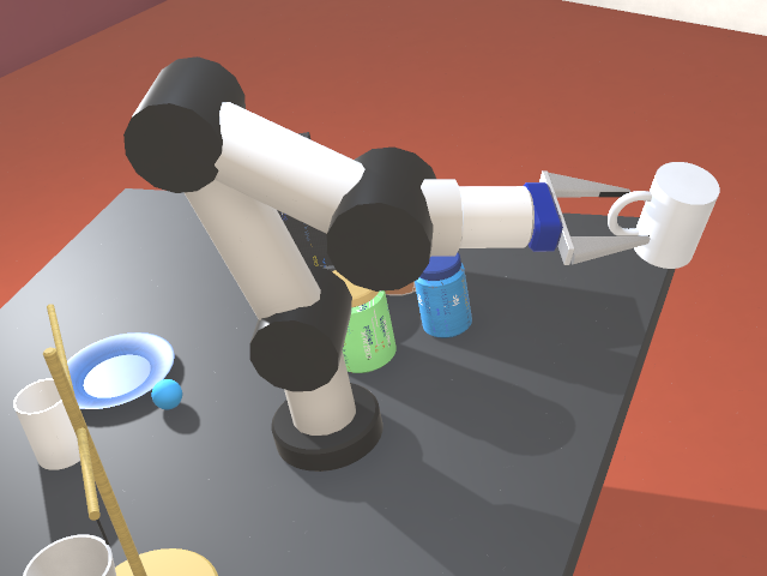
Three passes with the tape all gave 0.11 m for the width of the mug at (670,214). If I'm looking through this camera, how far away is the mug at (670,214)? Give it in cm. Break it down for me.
Physical span = 11.0 cm (your figure)
Edges: (625, 194), (704, 227)
Span in the image = sqrt((704 - 625)^2 + (227 - 194)^2) = 86 px
Focal length ≈ 1190 px
Distance from the camera = focal length * physical span / span in the image = 1190 * 11.0 / 86 = 152.2 cm
